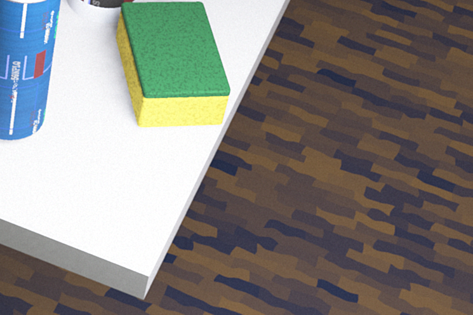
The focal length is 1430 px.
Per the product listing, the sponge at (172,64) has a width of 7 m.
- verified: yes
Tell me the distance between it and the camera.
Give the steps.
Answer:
7 m can't be right, so I'll go by the picture.
Real span ≈ 6.9 cm
Endpoints: (125, 75), (218, 52)
Span in the image = √((218 - 125)² + (75 - 52)²) = 96 px
Depth = focal length × real span / span in the image = 1430 × 6.9 / 96 = 102.8 cm
